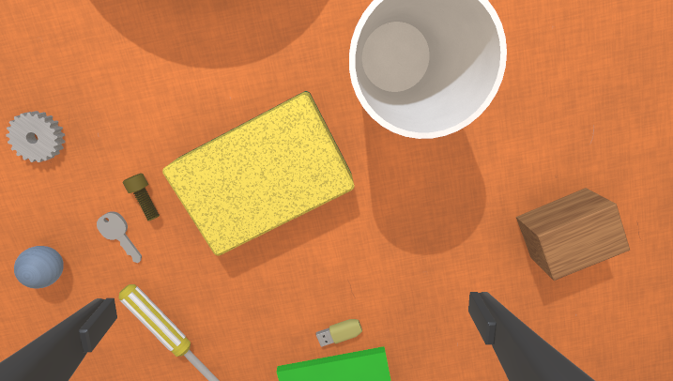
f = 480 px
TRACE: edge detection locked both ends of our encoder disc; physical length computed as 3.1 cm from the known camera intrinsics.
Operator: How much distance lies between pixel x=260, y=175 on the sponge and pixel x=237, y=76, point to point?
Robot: ~7.4 cm
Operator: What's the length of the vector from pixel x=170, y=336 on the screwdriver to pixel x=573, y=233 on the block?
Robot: About 31.1 cm.
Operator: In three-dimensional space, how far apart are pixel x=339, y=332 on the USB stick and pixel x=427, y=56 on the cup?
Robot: Roughly 22.3 cm in a straight line.
